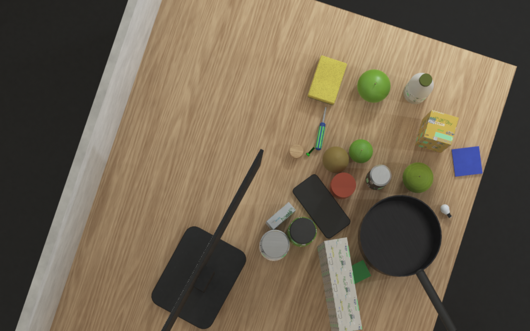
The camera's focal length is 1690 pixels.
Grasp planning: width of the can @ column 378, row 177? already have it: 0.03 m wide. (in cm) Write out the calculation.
Actual size: about 3.0 cm (given)
Answer: 3.0 cm
